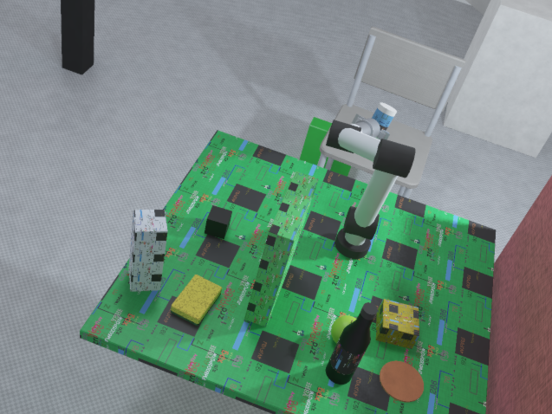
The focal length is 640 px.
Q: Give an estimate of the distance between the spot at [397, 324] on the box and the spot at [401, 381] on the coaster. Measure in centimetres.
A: 13
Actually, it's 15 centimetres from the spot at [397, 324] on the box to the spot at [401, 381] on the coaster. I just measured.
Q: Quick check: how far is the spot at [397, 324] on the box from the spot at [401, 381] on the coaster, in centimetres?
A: 15
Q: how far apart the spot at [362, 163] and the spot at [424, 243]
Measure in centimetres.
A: 108
